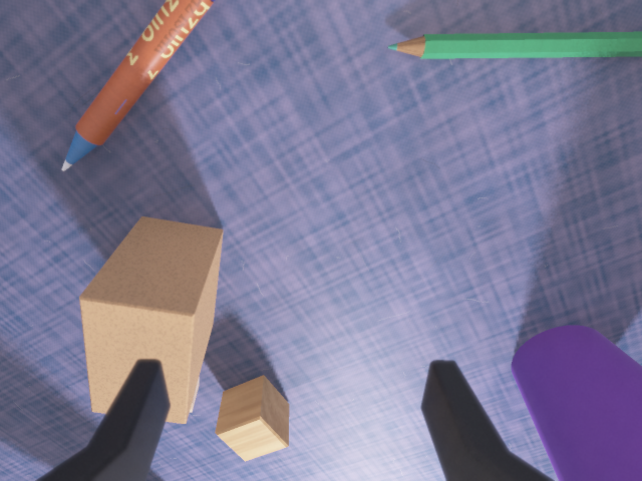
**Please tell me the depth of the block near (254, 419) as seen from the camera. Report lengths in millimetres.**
251 mm.

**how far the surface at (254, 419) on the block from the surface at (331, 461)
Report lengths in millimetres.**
123 mm.

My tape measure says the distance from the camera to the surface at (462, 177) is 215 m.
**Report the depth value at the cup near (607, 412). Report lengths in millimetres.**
213 mm.

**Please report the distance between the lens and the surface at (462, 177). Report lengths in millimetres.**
About 215 mm, going by the photo. Is 215 m a typo?

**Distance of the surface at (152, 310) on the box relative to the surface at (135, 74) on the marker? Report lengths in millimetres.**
103 mm.

